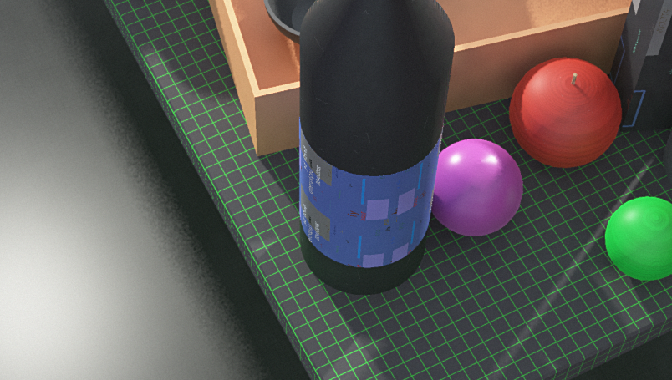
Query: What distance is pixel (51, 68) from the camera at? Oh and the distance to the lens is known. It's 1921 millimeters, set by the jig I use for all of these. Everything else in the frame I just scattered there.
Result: 1921 millimeters
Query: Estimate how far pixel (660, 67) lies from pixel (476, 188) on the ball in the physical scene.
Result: about 142 millimeters
